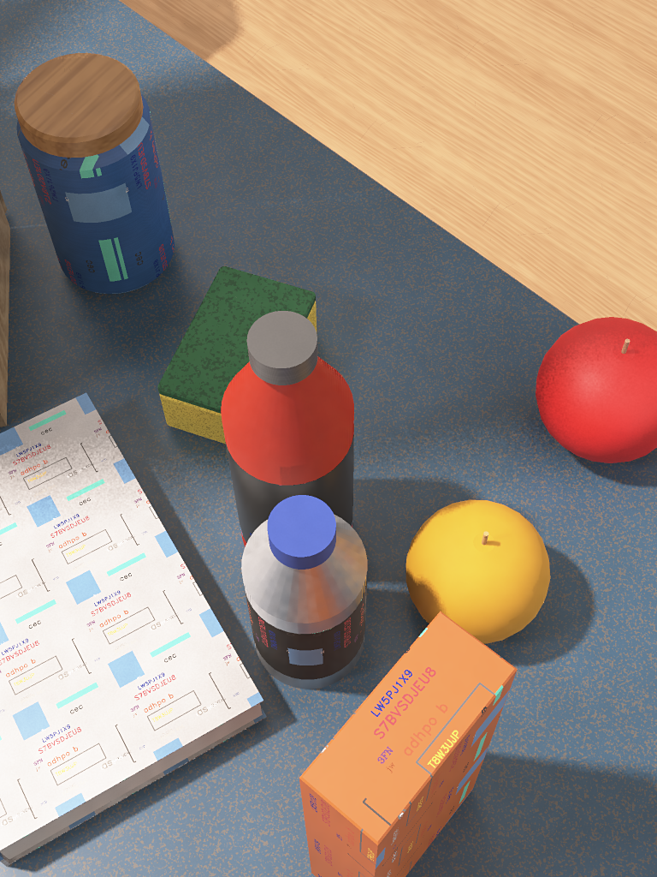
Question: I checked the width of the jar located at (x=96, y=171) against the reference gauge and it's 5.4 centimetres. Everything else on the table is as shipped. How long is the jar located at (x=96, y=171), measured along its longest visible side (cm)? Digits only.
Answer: 10.7

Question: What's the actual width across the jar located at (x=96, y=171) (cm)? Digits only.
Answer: 5.4

